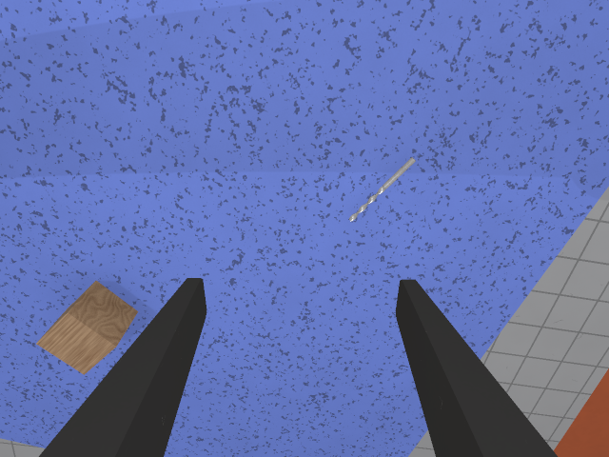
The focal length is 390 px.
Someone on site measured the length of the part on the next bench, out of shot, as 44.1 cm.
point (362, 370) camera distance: 33.1 cm
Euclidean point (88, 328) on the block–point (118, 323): 2.3 cm
